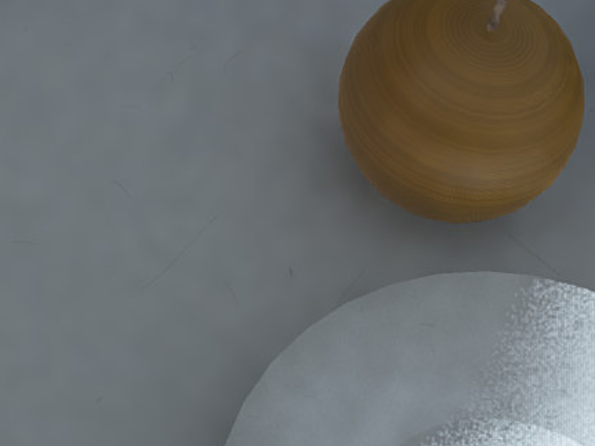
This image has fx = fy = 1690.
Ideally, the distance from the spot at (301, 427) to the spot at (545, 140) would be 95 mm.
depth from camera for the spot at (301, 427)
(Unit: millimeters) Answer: about 406 mm
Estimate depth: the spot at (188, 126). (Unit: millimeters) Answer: about 468 mm
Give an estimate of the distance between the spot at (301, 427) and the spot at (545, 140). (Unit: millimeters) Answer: about 96 mm
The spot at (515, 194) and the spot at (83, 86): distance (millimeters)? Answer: about 124 mm
